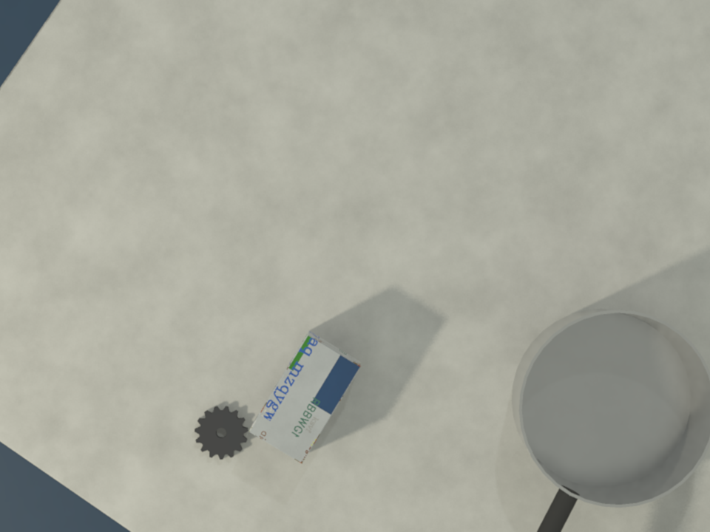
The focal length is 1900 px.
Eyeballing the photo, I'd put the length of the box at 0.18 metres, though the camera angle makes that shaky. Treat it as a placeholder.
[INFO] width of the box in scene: 0.06 metres
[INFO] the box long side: 0.12 metres
